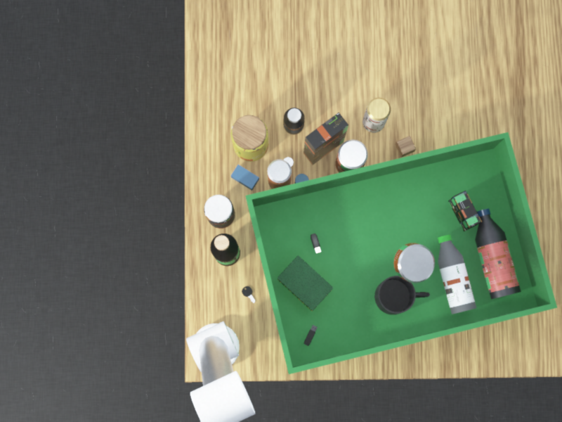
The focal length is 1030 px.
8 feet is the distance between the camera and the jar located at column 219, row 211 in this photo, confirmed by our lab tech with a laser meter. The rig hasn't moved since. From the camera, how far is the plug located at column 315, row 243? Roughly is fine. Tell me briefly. 8 feet.
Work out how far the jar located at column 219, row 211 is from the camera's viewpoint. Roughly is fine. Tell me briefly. 8 feet from the camera.
